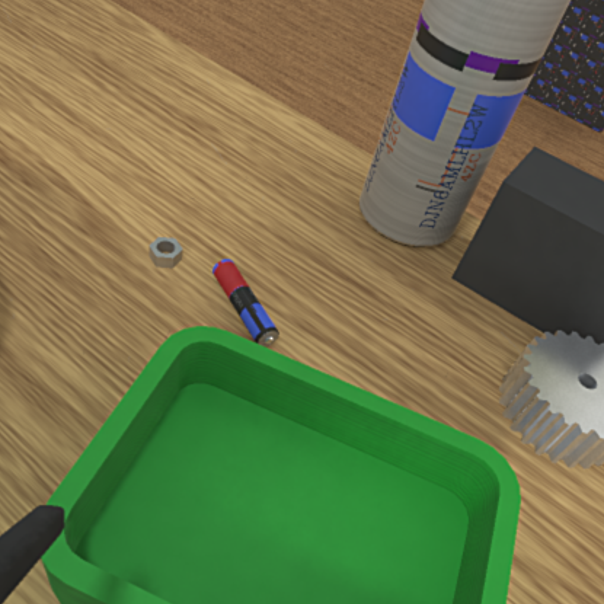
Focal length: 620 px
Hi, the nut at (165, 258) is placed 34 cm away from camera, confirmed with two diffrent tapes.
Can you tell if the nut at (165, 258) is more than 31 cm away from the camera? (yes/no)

Yes

